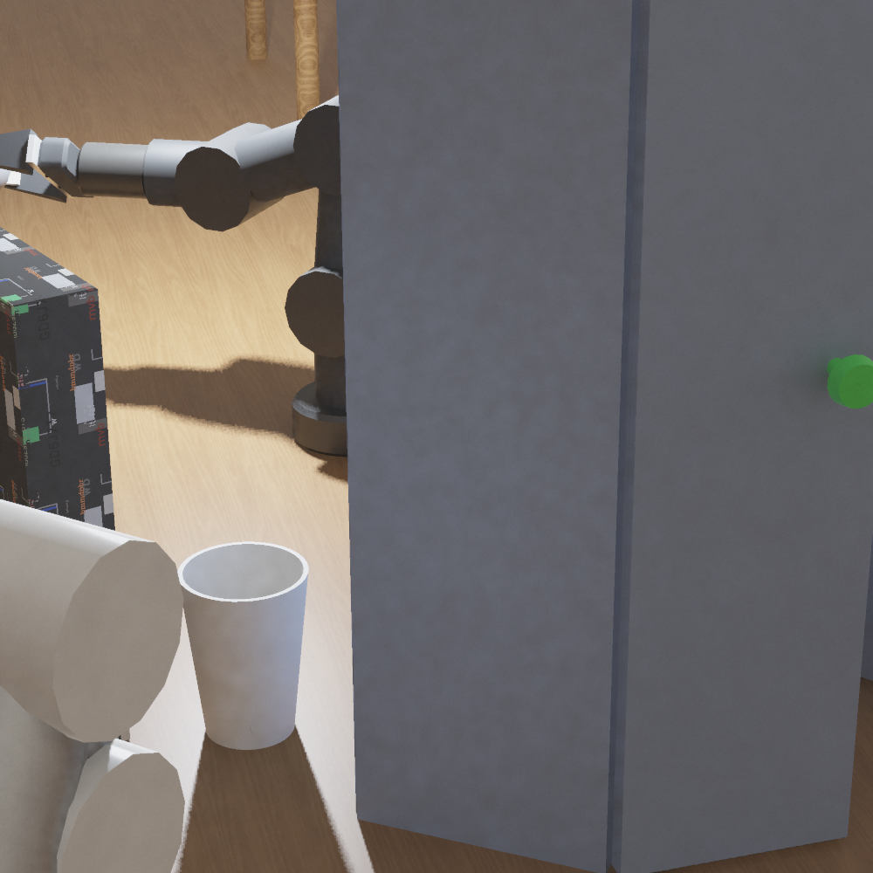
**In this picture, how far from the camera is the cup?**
1.3 m

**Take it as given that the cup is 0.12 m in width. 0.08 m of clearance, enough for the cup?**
No

